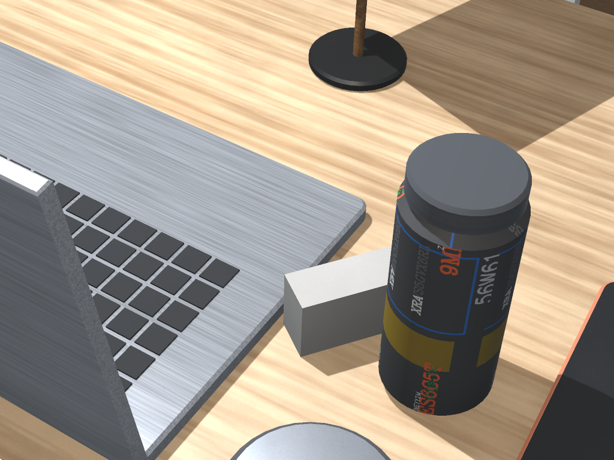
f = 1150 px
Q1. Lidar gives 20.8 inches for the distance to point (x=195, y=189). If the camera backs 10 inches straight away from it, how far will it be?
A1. 30.8 inches.

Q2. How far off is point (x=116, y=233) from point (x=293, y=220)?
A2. 3.1 inches.

